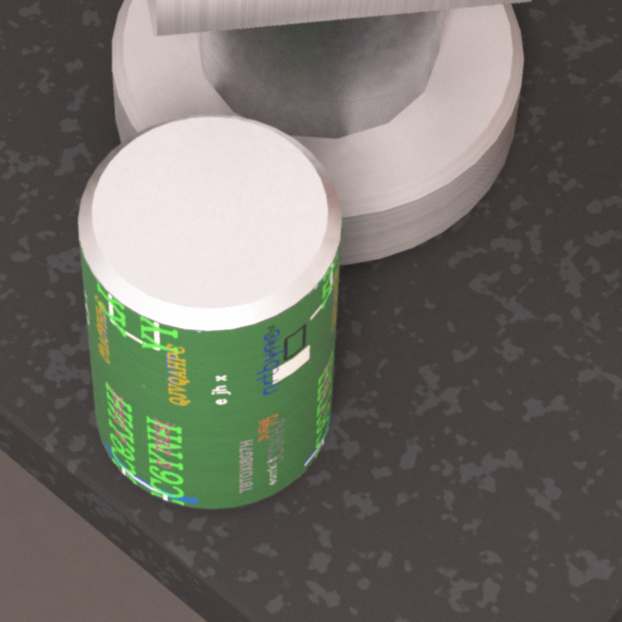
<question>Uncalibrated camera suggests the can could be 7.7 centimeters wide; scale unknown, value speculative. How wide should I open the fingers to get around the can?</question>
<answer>7.1 centimeters.</answer>
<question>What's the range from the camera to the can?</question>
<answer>69.2 centimeters.</answer>
